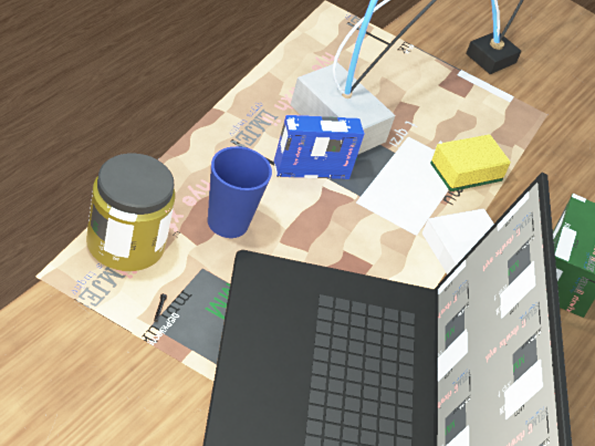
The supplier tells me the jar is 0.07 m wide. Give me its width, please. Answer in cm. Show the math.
Physical size ≈ 7.0 cm (from the question)
No estimate is needed, so the answer is 7.0 cm.
